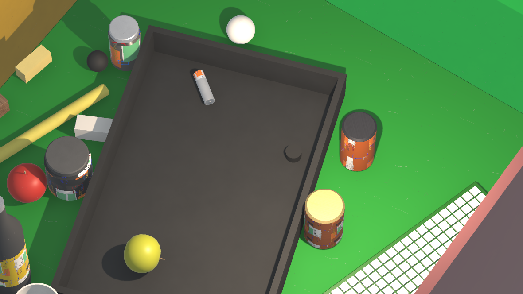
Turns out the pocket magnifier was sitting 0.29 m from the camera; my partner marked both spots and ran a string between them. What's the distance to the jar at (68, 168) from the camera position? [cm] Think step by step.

True span ≈ 8.7 cm
Endpoints: (45, 171), (91, 164)
Apparent span = √((91 − 45)² + (171 − 164)²) = 47 px
Focal length ≈ 2200 px
Depth = focal length × true span / apparent span = 2200 × 8.7 / 47 = 407.2 cm
